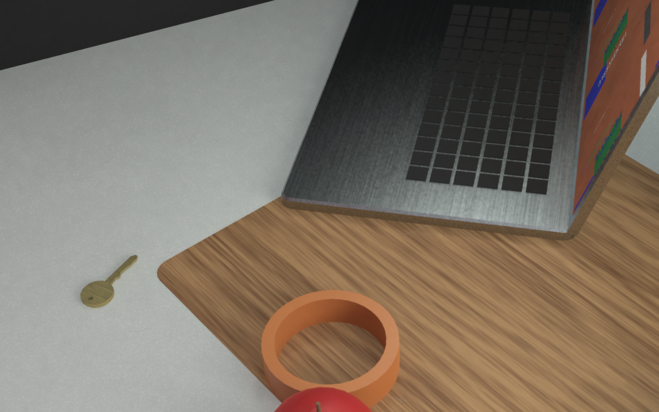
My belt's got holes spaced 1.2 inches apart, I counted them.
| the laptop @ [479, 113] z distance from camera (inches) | 37 |
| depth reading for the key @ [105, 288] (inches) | 32 |
